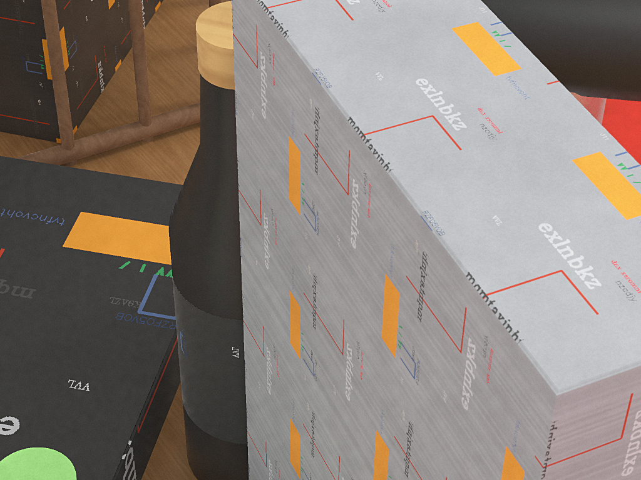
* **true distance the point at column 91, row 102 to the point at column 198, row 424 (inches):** 11
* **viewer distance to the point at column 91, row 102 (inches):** 33
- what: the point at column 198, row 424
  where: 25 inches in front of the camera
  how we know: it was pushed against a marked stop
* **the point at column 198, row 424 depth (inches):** 25
